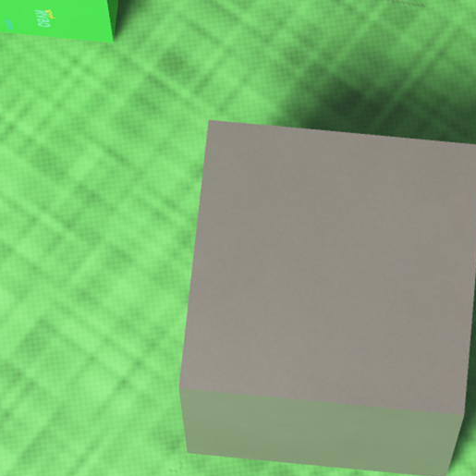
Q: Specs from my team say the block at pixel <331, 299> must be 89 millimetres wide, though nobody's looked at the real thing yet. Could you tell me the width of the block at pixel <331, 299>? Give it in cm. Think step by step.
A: Depth: about 55.1 cm
Opposite edges: (191, 285), (471, 312)
Apparent size = sqrt((471 - 191)^2 + (312 - 285)^2) = 281 px
Focal length: about 2660 px
Physical size = depth * apparent size / focal length = 55.1 * 281 / 2660 = 5.8 cm
